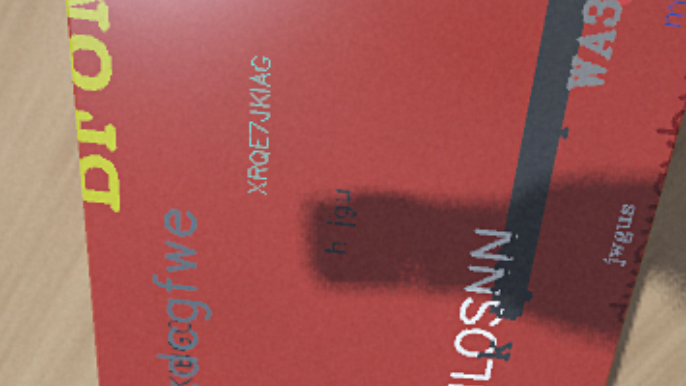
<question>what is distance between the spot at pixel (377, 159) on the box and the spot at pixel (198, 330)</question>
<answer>Approx. 5.6 centimeters</answer>
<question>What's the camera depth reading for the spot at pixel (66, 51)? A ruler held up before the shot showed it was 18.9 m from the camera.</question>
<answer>About 18.9 centimeters, going by the photo. Is 18.9 m a typo?</answer>
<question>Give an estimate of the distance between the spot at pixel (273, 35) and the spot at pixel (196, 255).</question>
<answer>Approx. 4.9 centimeters</answer>
